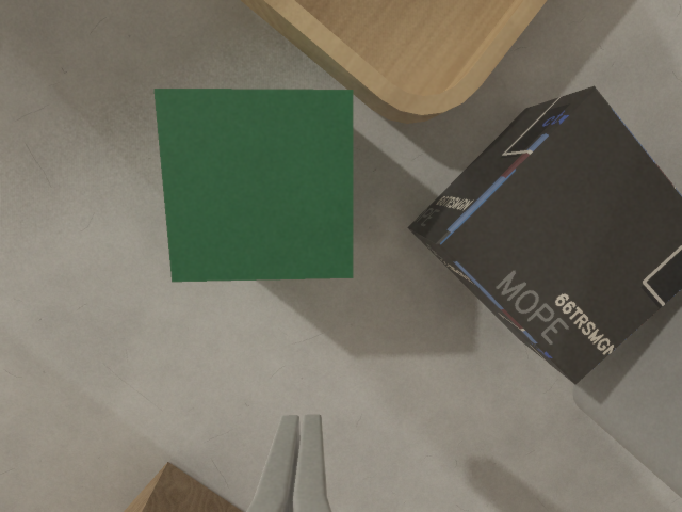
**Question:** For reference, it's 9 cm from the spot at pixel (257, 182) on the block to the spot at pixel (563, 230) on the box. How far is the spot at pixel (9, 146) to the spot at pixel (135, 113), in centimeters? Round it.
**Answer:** 5

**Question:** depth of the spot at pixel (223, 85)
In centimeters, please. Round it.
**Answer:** 14

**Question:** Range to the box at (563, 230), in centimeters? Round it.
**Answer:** 12

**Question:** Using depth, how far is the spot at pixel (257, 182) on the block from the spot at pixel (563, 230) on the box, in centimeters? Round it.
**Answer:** 9

